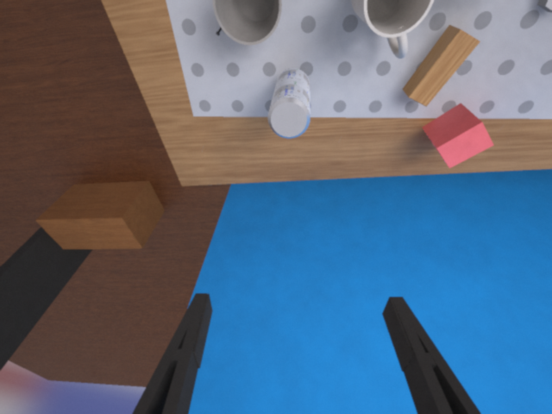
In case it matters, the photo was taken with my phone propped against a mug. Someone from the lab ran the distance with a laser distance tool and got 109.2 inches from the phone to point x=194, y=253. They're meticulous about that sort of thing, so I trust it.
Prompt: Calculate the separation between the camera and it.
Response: 109.2 inches.

